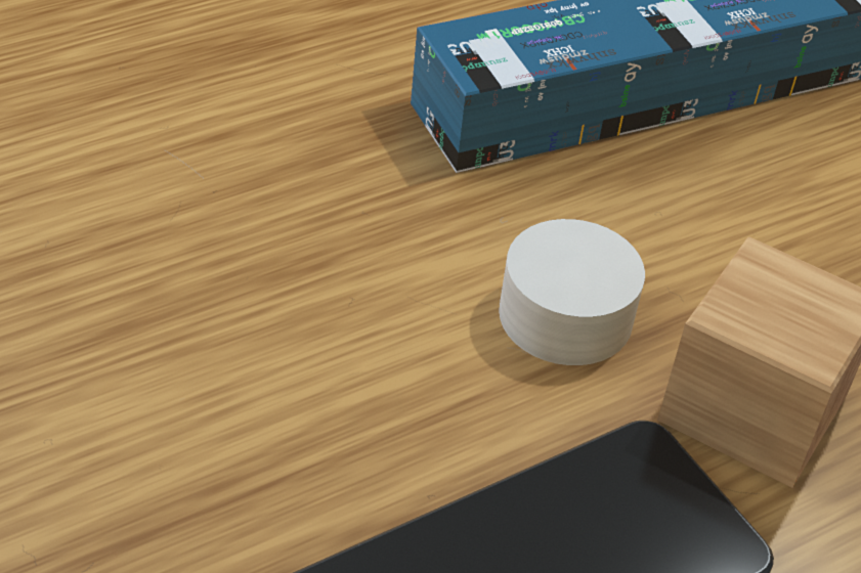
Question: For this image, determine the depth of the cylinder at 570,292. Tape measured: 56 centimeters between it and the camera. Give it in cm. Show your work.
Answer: Distance from the camera ≈ 56.0 cm (from the question)
So the depth is 56.0 cm.
